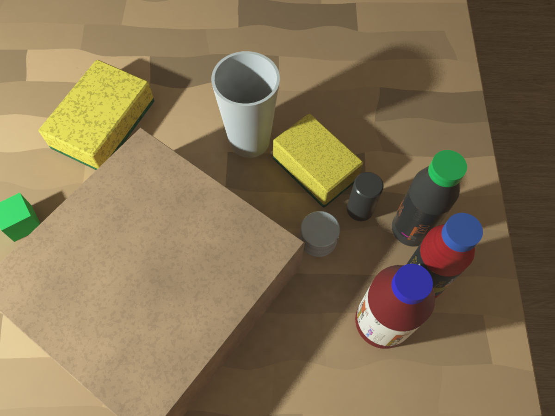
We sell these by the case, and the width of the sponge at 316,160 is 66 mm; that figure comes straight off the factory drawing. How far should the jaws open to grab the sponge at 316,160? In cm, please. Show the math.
Actual size = 6.6 cm (given)
There's nothing to calculate: the width is 6.6 cm.
